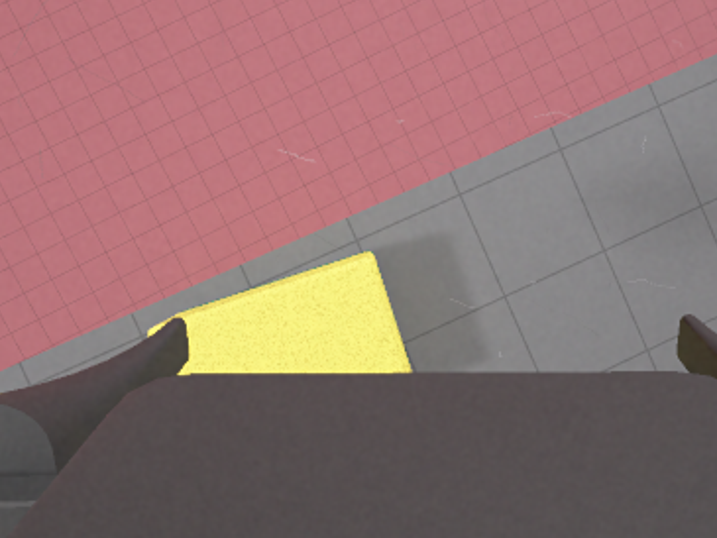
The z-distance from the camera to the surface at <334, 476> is 61 mm.
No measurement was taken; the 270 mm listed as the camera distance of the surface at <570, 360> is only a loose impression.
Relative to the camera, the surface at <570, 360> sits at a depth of 287 mm.
